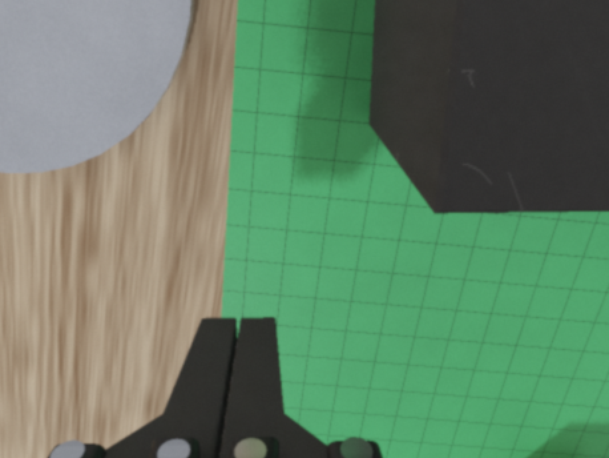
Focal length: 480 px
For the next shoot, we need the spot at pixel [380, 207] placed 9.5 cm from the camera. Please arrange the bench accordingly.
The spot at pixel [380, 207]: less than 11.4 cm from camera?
No.
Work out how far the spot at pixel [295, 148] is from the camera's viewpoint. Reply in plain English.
The depth is 13.2 cm.
